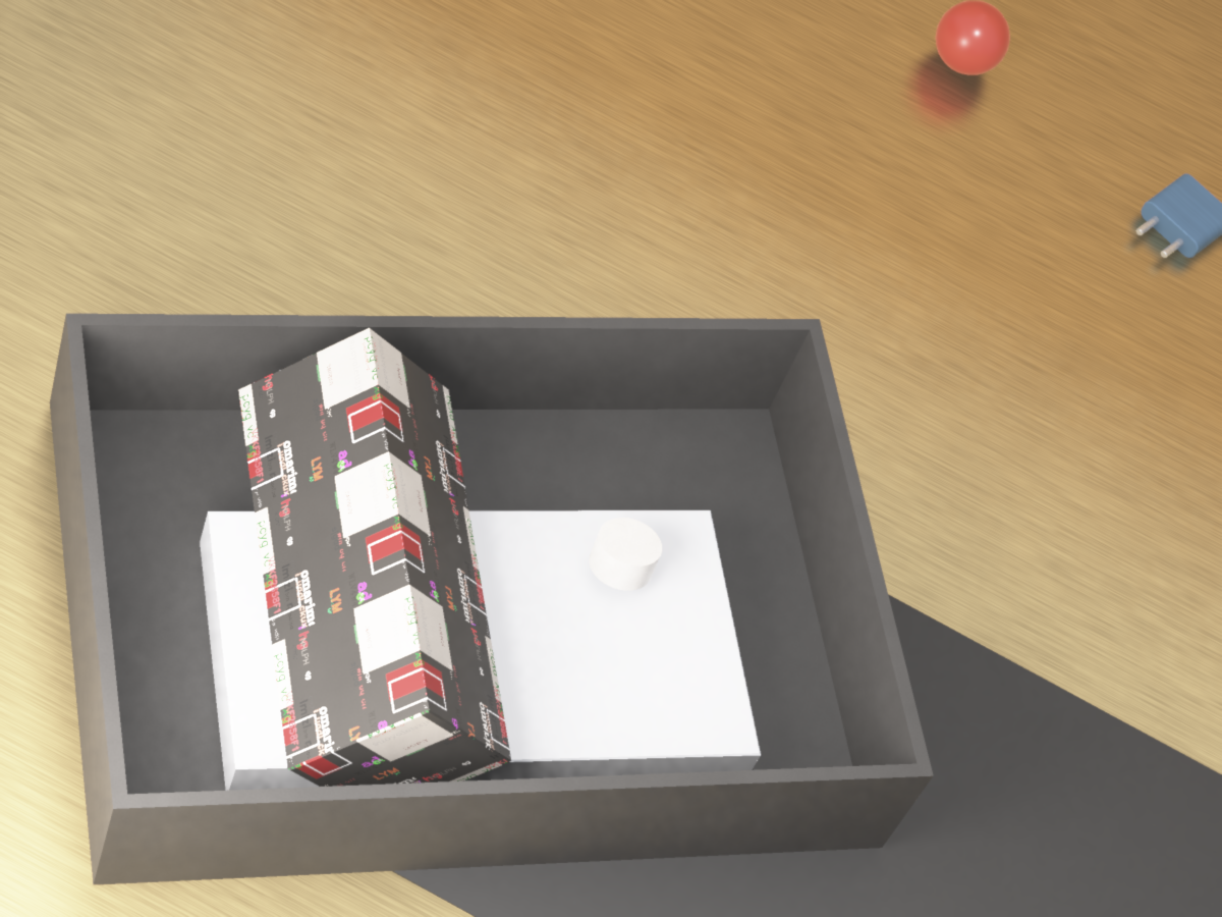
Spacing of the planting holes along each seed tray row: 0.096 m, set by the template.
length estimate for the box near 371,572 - 0.21 m
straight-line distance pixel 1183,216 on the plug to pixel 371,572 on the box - 0.6 m
